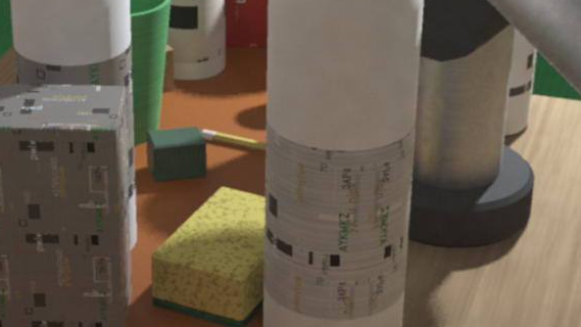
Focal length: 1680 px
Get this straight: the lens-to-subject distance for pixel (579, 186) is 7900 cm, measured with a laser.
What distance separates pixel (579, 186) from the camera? 7900 cm can't be right. It looks like about 124.7 cm.
